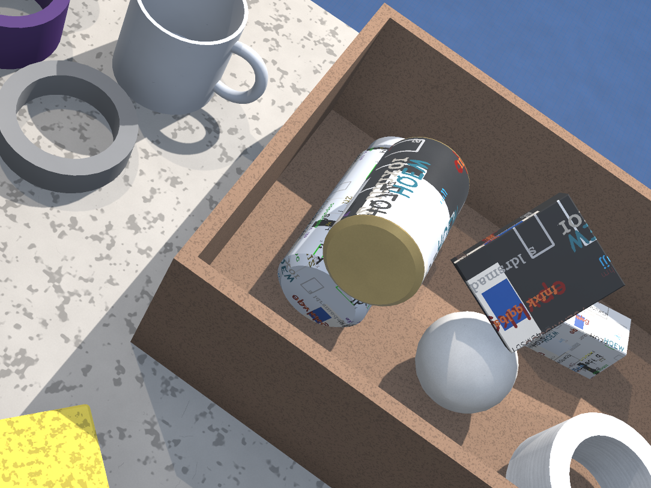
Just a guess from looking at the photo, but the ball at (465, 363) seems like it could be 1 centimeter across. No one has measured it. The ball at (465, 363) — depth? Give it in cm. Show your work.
Physical span ~ 7.1 cm
Edge pixels: (430, 325), (499, 403)
Apparent span = sqrt((499 - 430)**2 + (403 - 325)**2) = 104 px
Focal length ~ 990 px
Distance from the camera = focal length * physical span / apparent span = 990 * 7.1 / 104 = 67.6 cm
